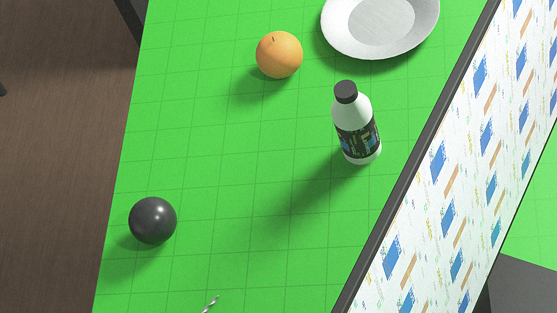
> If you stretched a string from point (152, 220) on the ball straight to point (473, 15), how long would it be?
~22.1 inches.
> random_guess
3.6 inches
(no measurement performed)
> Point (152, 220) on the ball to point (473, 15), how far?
~22.1 inches.
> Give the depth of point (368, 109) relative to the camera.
~49.7 inches.
